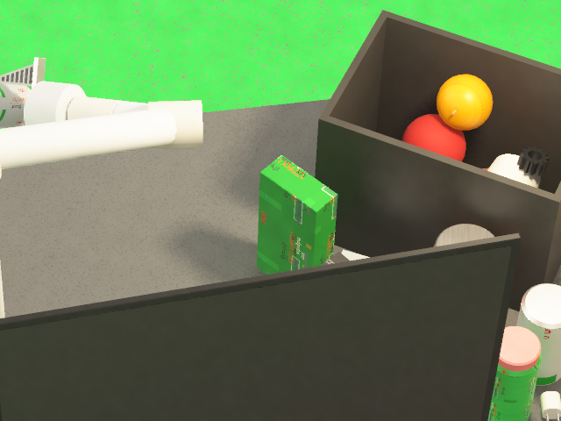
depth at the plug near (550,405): 2.5 meters
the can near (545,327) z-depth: 2.46 meters
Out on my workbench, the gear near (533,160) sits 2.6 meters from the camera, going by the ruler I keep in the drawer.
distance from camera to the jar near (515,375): 2.45 meters
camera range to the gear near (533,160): 2.6 meters
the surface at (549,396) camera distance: 2.55 meters
